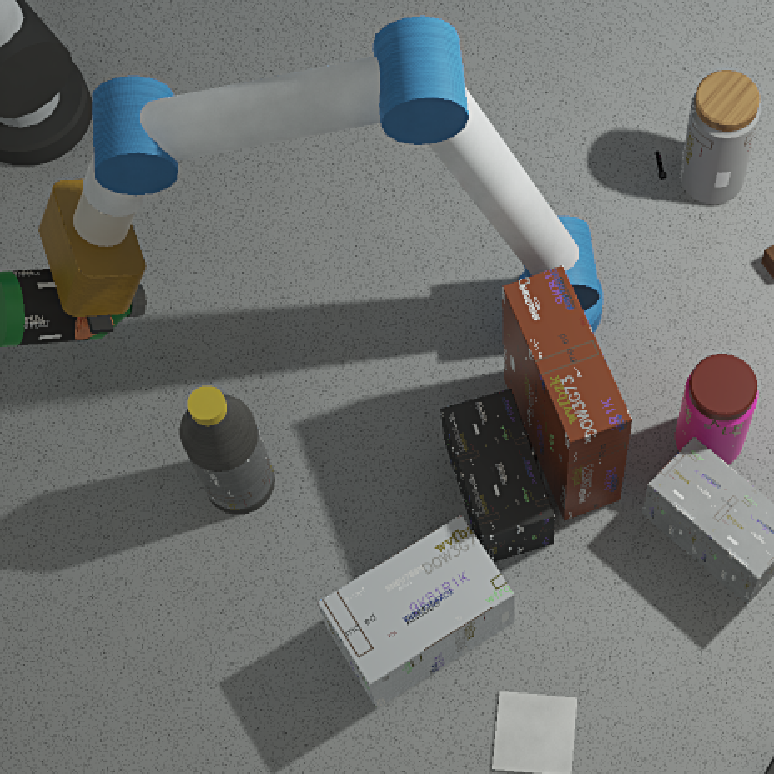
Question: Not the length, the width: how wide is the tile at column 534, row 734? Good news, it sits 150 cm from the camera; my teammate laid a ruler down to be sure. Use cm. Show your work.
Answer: Distance ~ 150.0 cm (your figure)
Opposite edges: (495, 730), (573, 737)
Size in the image = sqrt((573 - 495)**2 + (737 - 730)**2) = 78 px
Focal length ~ 1760 px
Real size = distance * size in the image / focal length = 150.0 * 78 / 1760 = 6.6 cm
